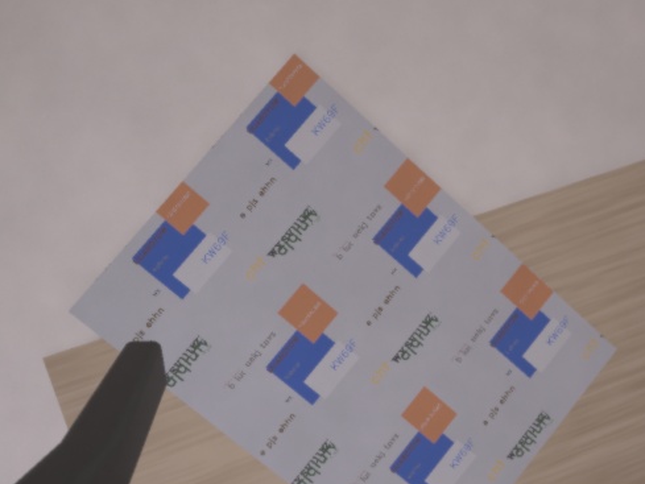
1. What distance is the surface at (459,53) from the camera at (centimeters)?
38.7
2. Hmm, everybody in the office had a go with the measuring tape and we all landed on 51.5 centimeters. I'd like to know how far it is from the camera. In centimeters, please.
51.5
